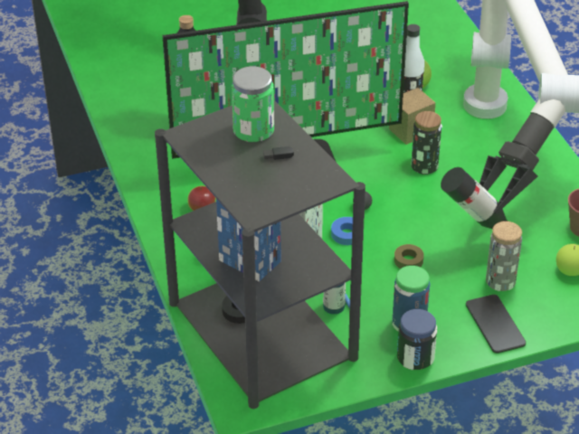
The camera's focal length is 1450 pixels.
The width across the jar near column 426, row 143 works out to 0.06m.
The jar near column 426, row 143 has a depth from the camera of 3.17m.
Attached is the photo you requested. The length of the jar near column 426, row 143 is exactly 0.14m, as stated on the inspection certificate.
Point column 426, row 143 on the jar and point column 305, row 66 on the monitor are 0.32m apart.
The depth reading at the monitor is 2.97m.
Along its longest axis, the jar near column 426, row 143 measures 0.14m.
